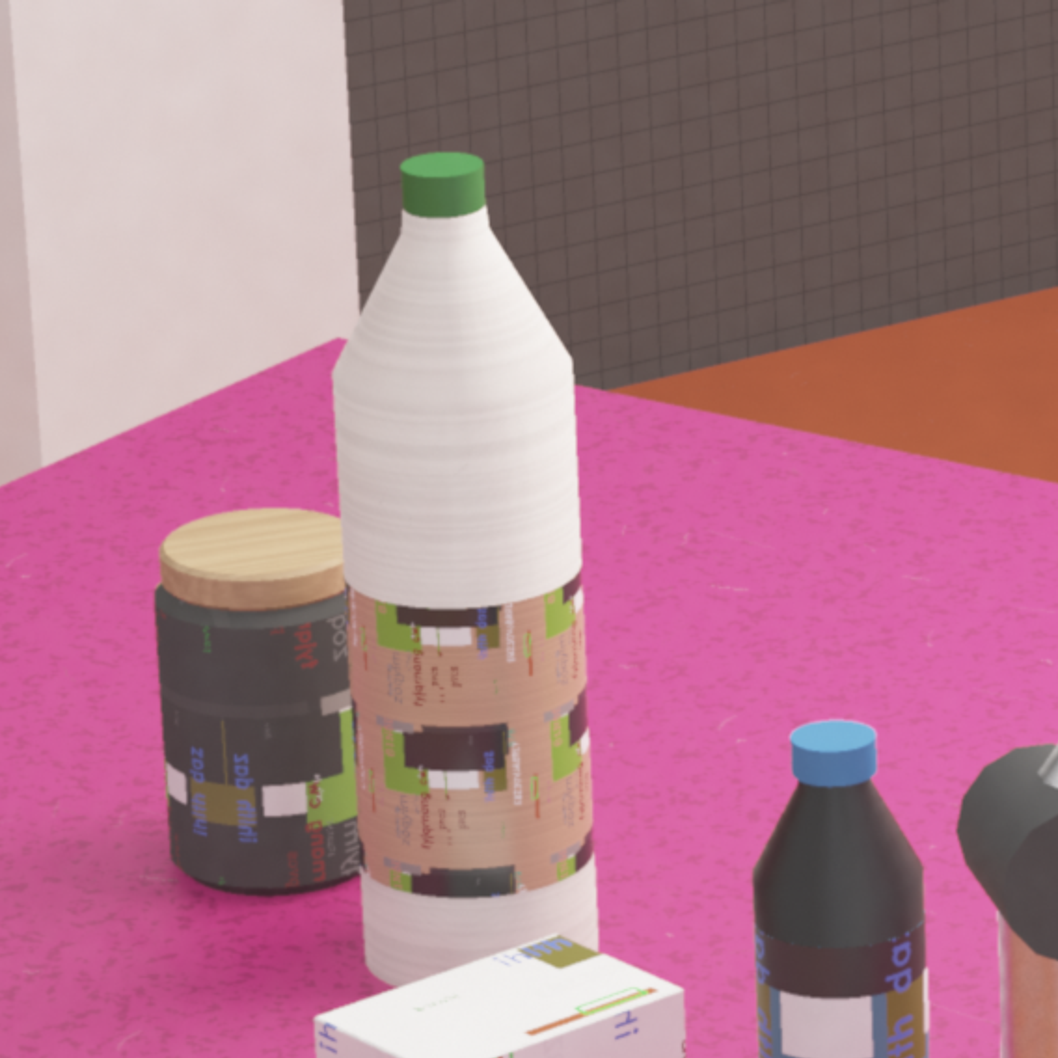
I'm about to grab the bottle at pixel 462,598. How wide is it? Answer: around 0.09m
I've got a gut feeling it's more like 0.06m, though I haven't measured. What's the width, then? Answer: around 0.09m
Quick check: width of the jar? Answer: around 0.07m
